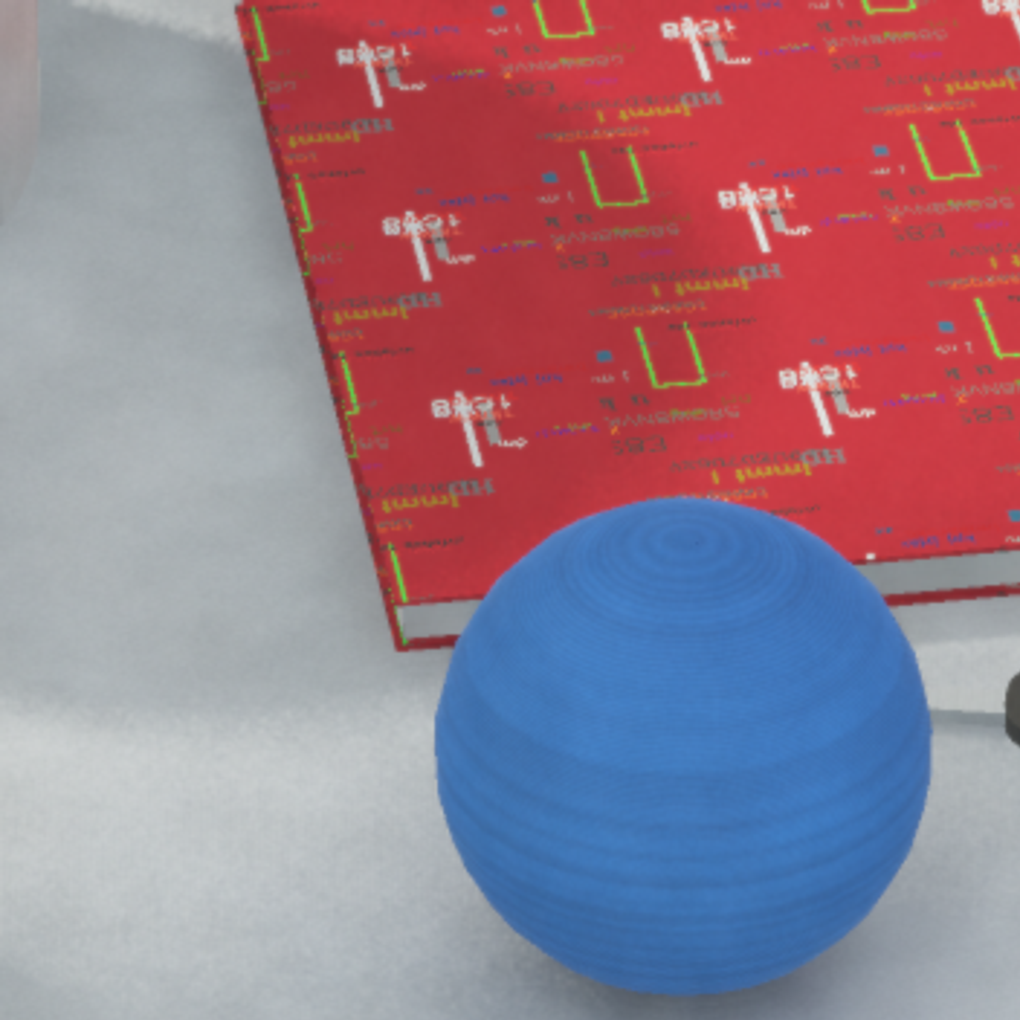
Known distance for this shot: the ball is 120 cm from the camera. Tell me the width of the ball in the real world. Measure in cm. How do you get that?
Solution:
Distance ~ 120.0 cm (your figure)
Edges: (436, 747), (931, 747)
Span in the image = 931 - 436 = 495 px
Focal length ~ 8090 px
True span = distance * span in the image / focal length = 120.0 * 495 / 8090 = 7.3 cm
